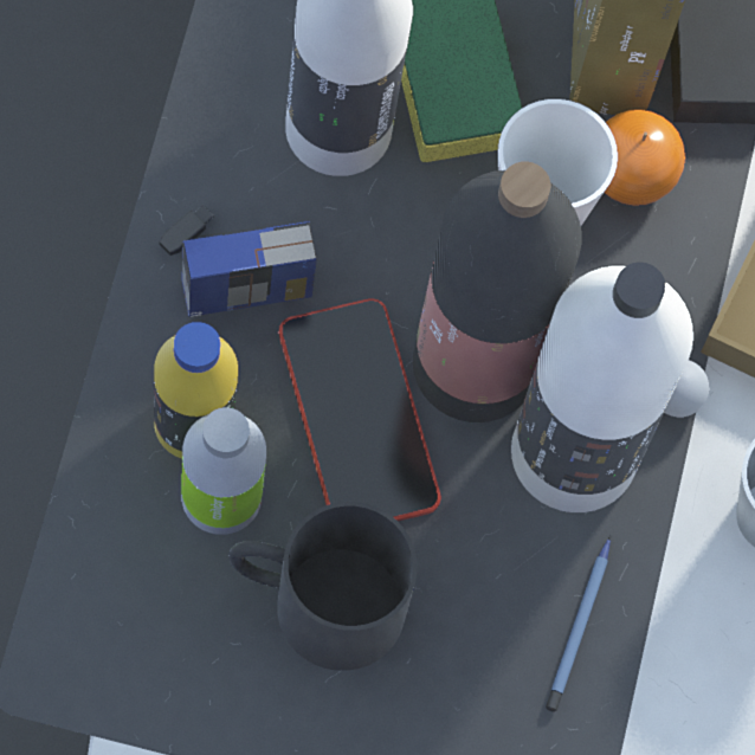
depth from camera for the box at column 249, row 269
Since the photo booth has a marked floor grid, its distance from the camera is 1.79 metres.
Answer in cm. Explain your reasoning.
Depth ≈ 179.0 cm (from the question)
No estimate is needed, so the answer is 179.0 cm.
